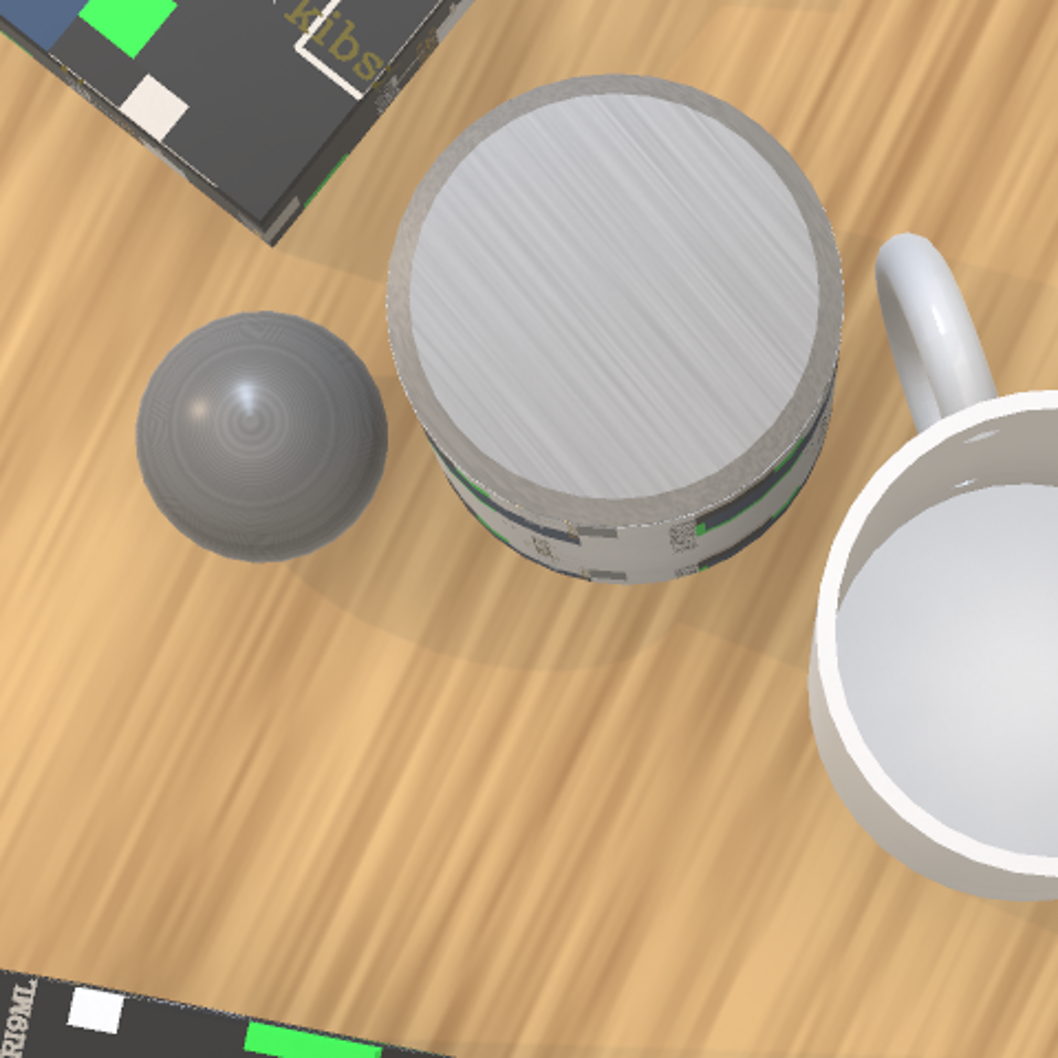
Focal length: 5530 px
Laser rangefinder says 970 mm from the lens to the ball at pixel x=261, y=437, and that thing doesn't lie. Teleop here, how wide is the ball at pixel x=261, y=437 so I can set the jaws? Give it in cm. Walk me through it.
Depth = 97.0 cm (given)
Edge pixels: (137, 436), (386, 436)
Span in the image = 386 - 137 = 249 px
Physical span = depth * span in the image / focal length = 97.0 * 249 / 5530 = 4.4 cm
